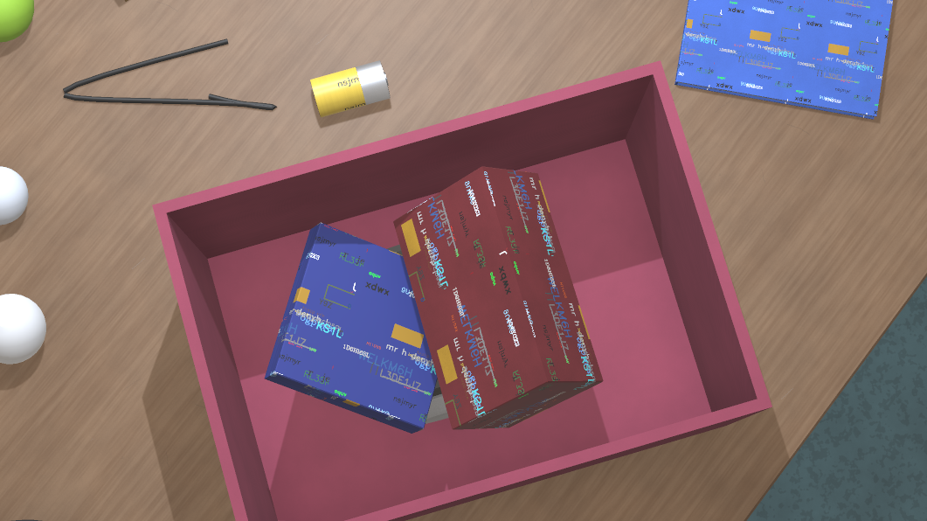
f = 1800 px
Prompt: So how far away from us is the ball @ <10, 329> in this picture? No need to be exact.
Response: 1.4m

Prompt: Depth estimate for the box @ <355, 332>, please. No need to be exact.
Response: 1.4m

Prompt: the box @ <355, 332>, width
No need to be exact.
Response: 0.1m

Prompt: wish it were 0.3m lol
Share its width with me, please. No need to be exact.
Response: 0.1m

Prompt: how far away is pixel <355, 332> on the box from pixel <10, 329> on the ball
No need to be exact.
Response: 0.3m

